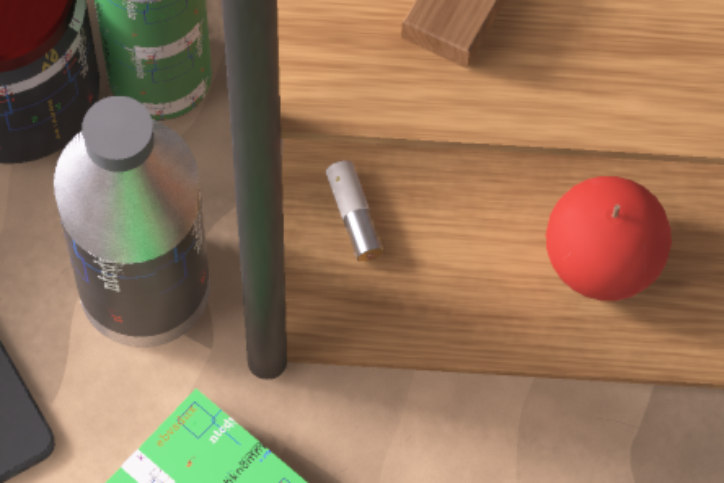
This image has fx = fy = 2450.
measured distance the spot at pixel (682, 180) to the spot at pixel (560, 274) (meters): 0.094
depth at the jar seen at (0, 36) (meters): 1.14
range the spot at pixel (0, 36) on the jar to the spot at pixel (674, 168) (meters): 0.344
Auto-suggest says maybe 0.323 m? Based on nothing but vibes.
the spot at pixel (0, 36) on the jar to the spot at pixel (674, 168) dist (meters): 0.344
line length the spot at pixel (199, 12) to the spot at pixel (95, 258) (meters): 0.141
